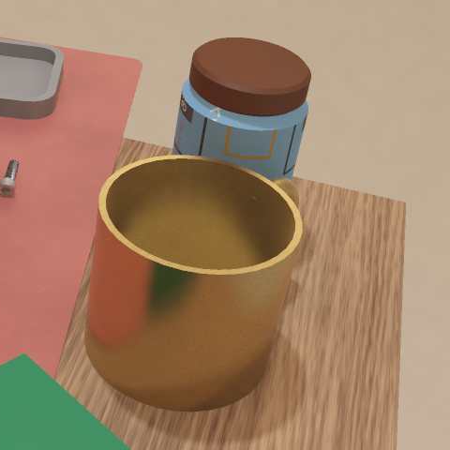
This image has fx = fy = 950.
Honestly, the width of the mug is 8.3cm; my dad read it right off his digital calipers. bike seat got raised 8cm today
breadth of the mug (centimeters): 8.3
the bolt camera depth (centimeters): 52.3
